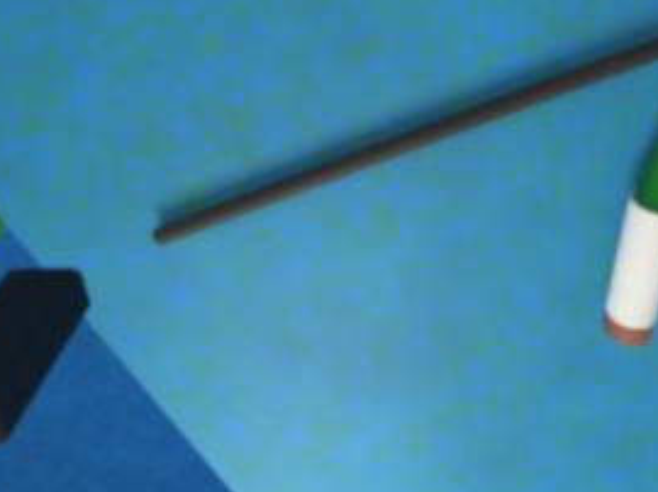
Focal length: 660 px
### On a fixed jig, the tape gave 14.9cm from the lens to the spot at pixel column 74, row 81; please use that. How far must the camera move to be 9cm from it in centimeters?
5.9

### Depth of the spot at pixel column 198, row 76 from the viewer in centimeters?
14.4

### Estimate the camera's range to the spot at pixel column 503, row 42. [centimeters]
13

